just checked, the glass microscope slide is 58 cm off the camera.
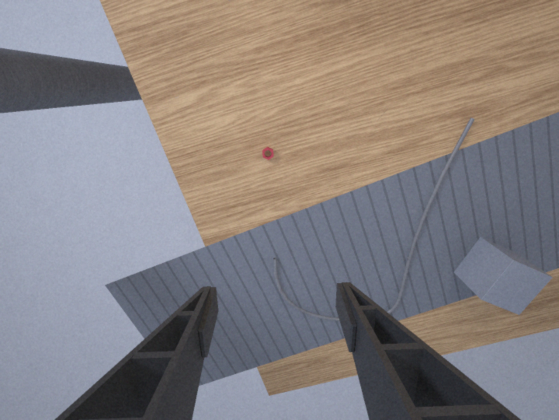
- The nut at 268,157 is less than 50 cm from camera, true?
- Yes
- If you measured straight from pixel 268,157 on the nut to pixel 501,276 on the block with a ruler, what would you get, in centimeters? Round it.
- 31 cm
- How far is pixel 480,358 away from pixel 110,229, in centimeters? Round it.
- 210 cm
